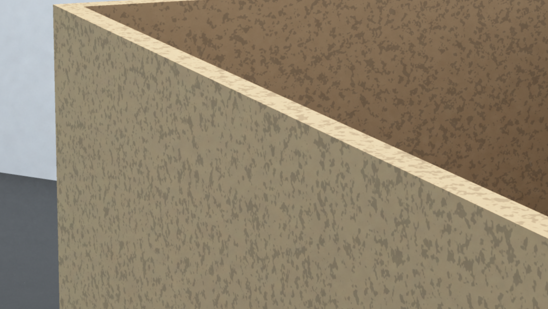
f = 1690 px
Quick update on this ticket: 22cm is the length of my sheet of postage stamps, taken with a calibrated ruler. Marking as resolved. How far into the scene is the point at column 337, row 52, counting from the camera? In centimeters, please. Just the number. 52
